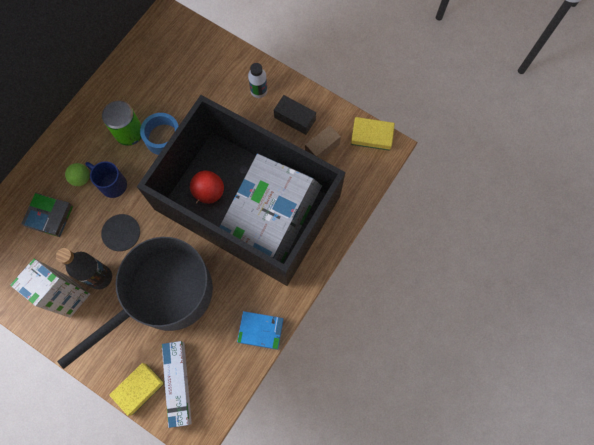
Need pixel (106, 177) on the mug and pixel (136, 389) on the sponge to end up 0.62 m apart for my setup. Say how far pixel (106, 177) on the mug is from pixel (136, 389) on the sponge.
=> Approximately 0.52 m.
